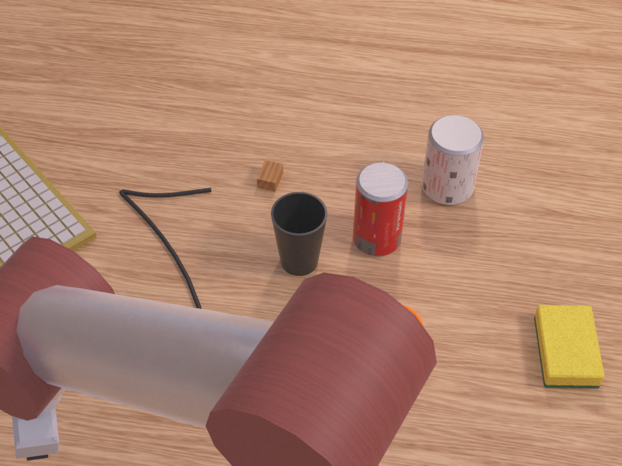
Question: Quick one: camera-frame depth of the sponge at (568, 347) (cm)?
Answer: about 126.7 cm

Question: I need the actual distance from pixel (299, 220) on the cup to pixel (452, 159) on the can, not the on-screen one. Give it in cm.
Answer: about 21.7 cm

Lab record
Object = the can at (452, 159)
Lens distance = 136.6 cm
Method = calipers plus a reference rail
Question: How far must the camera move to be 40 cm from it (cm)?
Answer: 96.6 cm

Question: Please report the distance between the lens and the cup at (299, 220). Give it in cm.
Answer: about 135.7 cm

